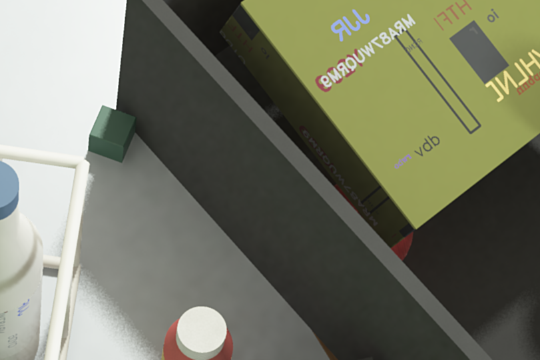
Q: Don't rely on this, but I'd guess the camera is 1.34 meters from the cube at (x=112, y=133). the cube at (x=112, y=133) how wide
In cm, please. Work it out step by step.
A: Depth ≈ 158.8 cm
Endpoints: (92, 126), (130, 140)
Span in the image = √((130 − 92)² + (140 − 126)²) = 40 px
Focal length ≈ 2410 px
Physical span = depth × span in the image ÷ focal length = 158.8 × 40 ÷ 2410 = 2.6 cm
